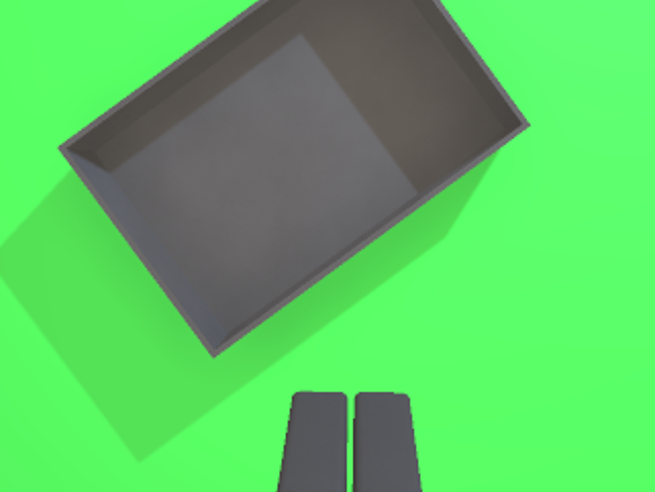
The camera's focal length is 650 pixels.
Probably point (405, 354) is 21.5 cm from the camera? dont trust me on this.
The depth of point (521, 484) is 35.6 cm.
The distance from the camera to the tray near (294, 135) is 33.7 cm.
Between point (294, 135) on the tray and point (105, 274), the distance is 12.4 cm.
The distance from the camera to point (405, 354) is 35 cm.
